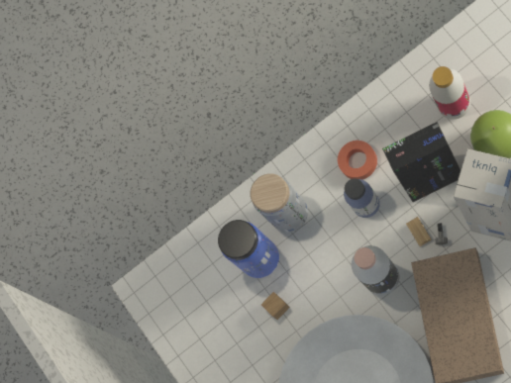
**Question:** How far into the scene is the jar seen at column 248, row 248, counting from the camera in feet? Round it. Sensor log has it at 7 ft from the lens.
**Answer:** 7 ft

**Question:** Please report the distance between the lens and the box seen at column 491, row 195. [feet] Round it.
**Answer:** 7 ft

